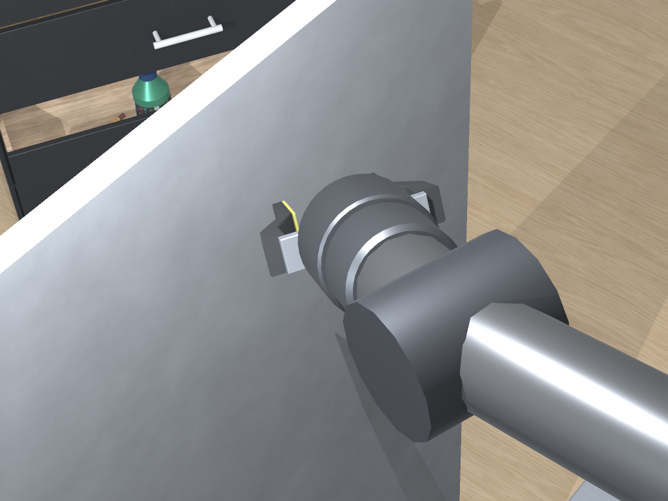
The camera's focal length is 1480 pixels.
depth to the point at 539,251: 2502 mm
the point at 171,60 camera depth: 2351 mm
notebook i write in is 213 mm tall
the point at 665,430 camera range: 589 mm
